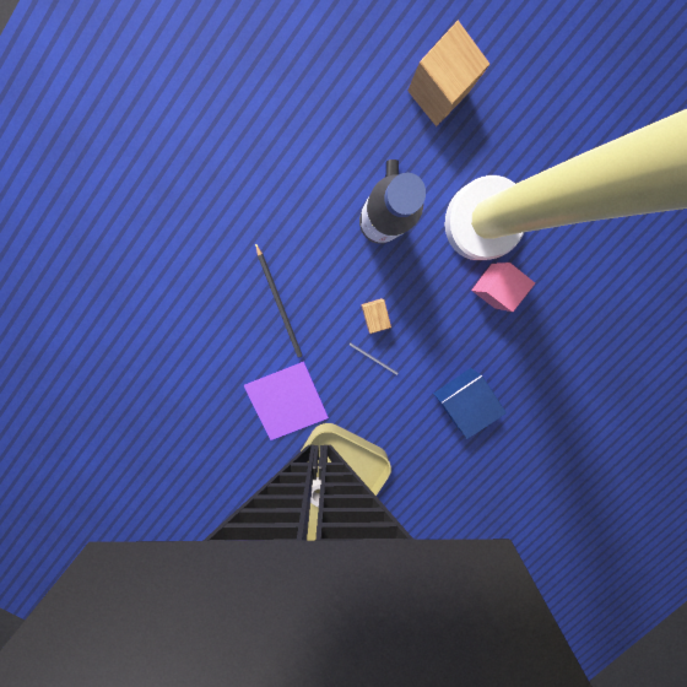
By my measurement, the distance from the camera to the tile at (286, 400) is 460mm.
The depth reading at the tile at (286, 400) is 460mm.
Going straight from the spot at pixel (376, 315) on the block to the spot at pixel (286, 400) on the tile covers 180mm.
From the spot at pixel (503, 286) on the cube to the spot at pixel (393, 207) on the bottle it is 205mm.
